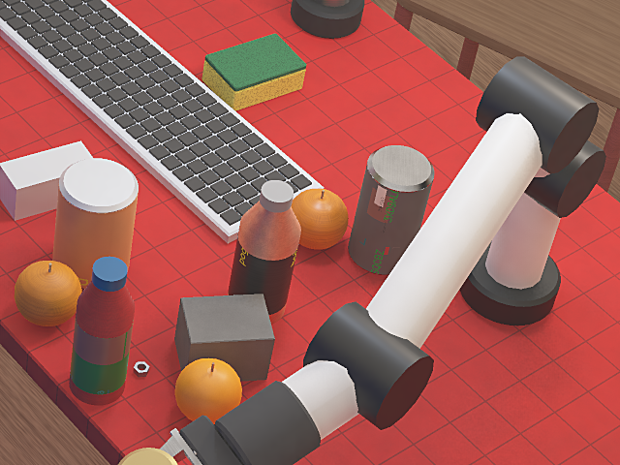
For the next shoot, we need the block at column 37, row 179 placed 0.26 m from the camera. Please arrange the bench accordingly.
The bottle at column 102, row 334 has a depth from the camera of 1.68 m.
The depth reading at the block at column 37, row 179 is 1.88 m.
